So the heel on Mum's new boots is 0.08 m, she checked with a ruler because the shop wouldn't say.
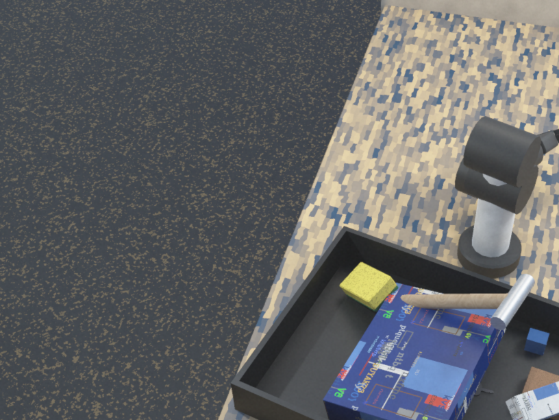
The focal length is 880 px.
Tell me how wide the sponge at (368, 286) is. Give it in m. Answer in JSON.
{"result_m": 0.07}

